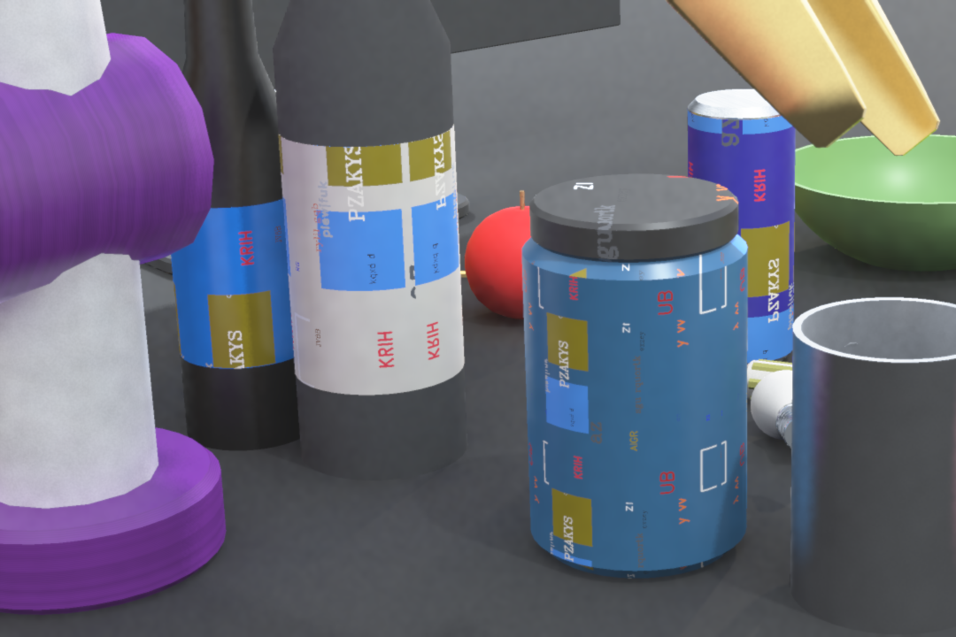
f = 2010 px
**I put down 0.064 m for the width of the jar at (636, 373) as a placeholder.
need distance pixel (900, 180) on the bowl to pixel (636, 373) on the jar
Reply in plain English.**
Looks like 0.552 m.

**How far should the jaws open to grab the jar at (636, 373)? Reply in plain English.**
Roughly 0.085 m.

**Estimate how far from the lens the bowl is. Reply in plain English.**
It's roughly 1.258 m from the lens.

